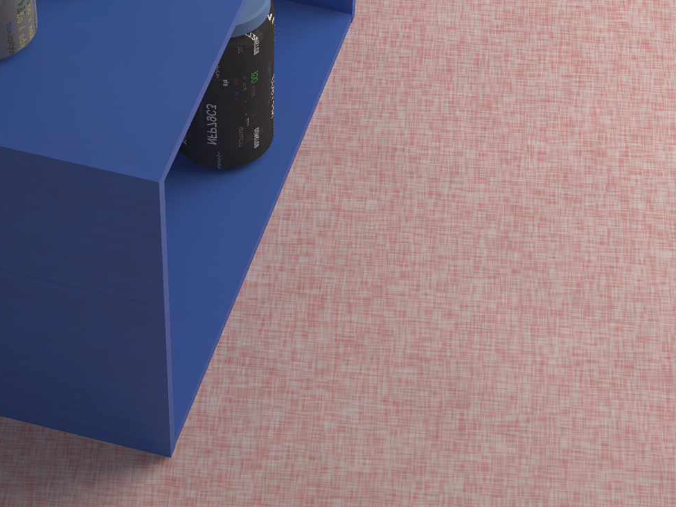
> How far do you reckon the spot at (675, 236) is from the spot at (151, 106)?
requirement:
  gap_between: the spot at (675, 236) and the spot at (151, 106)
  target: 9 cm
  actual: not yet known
49 cm
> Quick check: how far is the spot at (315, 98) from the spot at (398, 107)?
7 cm
